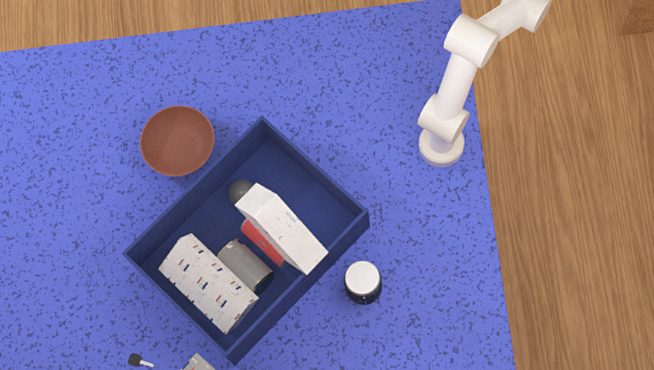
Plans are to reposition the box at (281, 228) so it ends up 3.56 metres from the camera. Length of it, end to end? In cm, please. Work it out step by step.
Depth: about 217.8 cm
Endpoints: (248, 192), (315, 264)
Size in pixels = sqrt((315 - 248)^2 + (264 - 192)^2) = 98 px
Focal length: about 1120 px
Real size = depth * size in pixels / focal length = 217.8 * 98 / 1120 = 19.1 cm
